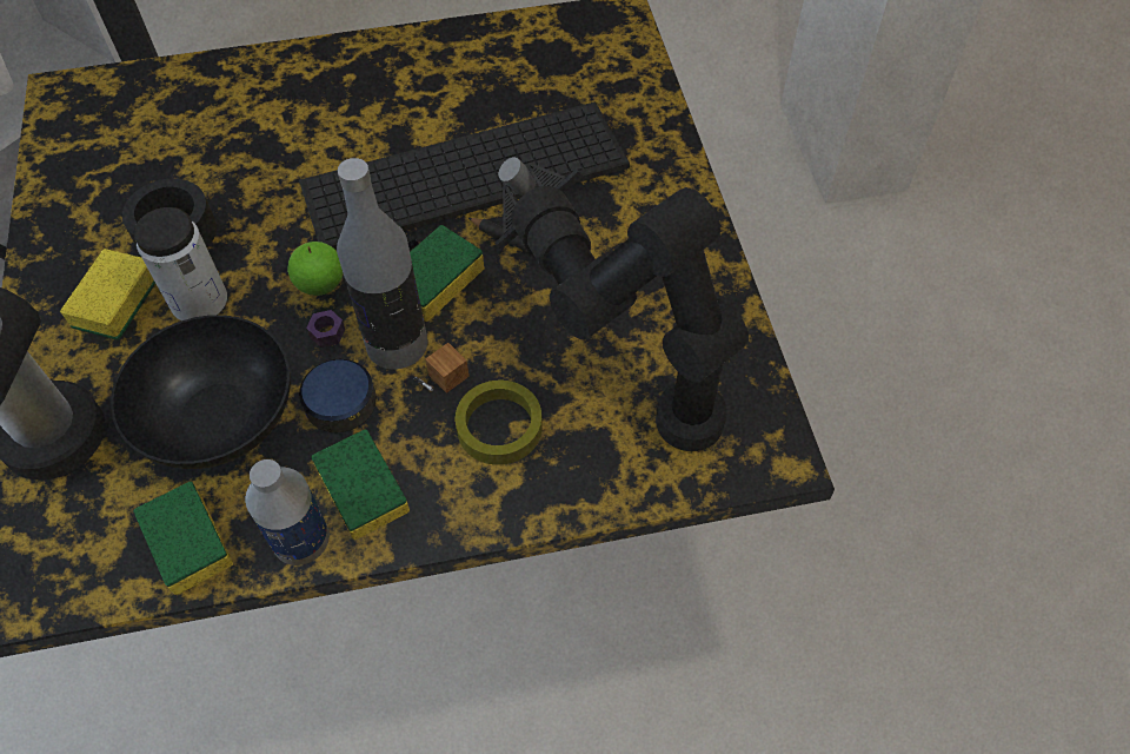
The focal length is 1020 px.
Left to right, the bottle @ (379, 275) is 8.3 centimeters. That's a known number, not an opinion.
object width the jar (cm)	8.1
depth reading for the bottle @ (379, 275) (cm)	126.2
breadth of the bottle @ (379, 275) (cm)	8.3
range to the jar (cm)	137
